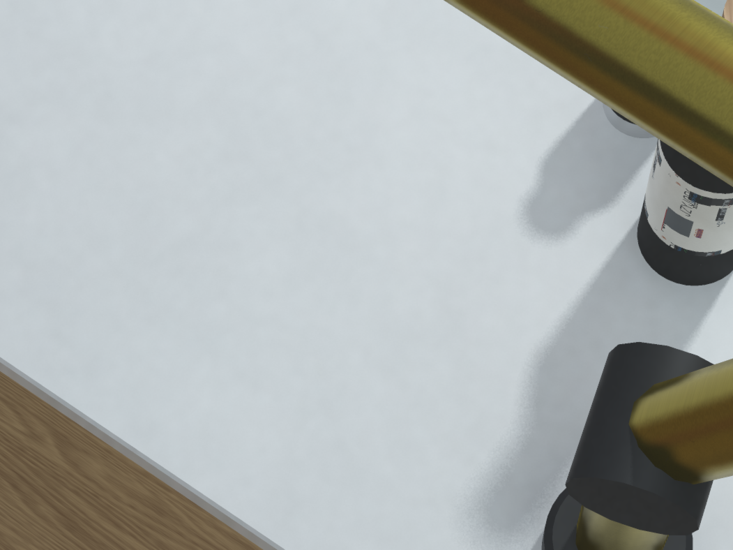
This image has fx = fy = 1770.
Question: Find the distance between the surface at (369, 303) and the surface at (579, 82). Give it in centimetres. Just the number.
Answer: 40.2

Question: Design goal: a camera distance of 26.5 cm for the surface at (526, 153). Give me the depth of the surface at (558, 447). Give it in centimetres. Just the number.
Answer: 92.9

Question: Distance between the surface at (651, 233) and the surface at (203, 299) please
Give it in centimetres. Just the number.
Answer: 24.5

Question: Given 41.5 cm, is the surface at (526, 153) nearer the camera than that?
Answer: nope

